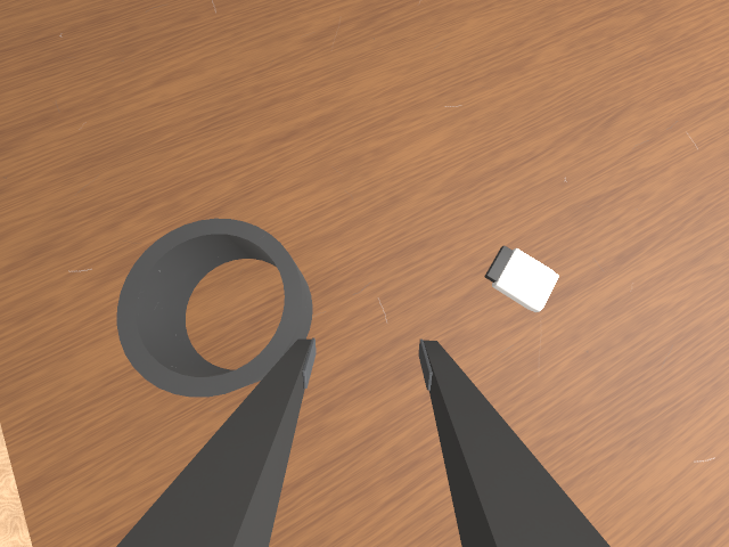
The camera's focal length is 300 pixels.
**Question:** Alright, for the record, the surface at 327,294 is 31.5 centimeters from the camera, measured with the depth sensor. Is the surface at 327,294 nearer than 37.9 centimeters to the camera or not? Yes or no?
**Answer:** Yes

